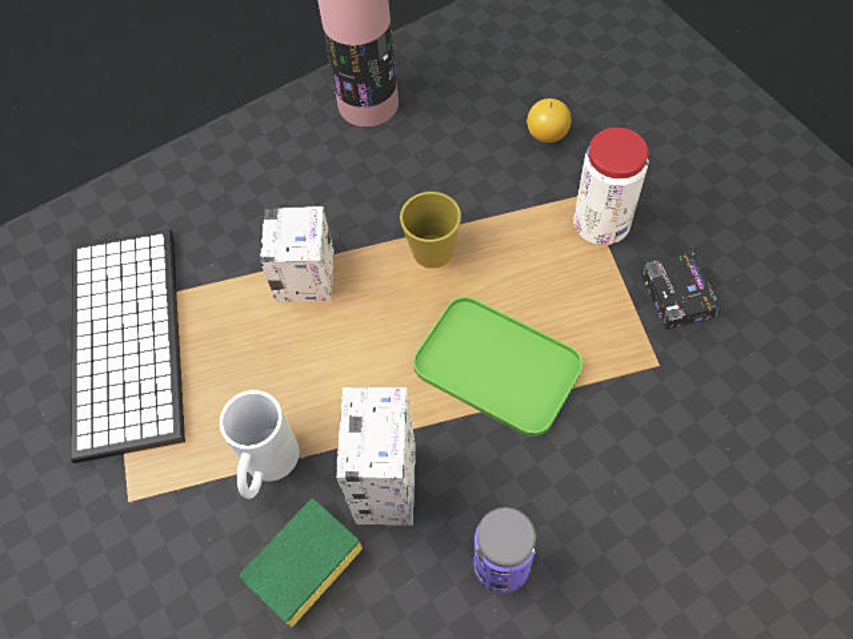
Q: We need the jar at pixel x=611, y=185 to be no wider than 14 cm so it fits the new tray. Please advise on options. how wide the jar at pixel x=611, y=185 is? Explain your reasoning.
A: Depth ≈ 103.6 cm
Edges: (581, 177), (639, 194)
Apparent size = √((639 - 581)² + (194 - 177)²) = 60 px
Focal length ≈ 870 px
True size = depth · apparent size / focal length = 103.6 · 60 / 870 = 7.1 cm
